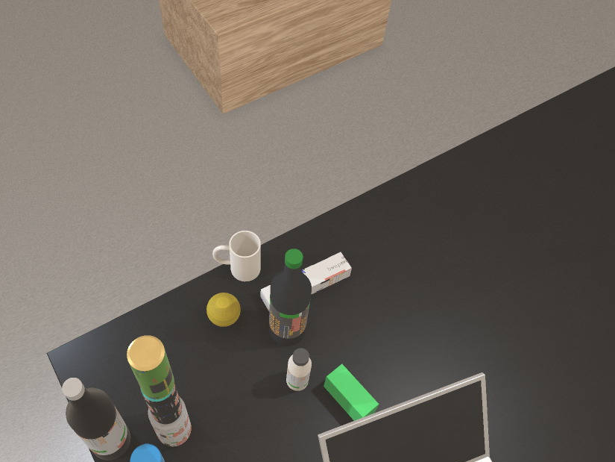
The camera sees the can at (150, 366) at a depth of 91 centimetres.
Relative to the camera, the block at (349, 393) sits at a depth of 122 centimetres.
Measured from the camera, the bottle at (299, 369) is 120 centimetres away.
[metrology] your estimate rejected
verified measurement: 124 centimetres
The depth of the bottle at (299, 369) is 124 centimetres.
